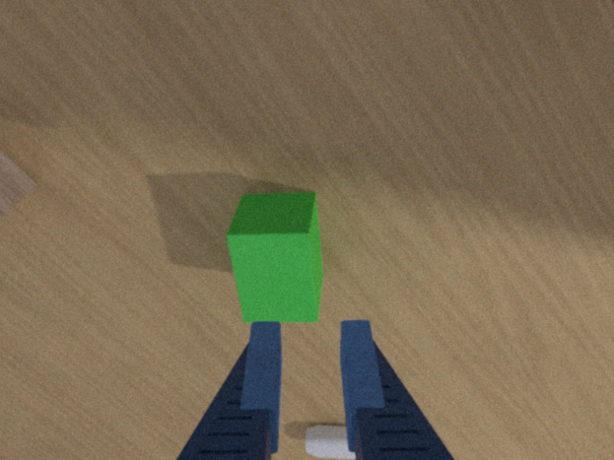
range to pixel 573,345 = 10 inches
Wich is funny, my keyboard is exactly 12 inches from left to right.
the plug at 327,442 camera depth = 12 inches
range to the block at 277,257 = 8 inches
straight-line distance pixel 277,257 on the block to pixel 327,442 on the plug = 5 inches
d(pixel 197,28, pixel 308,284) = 4 inches
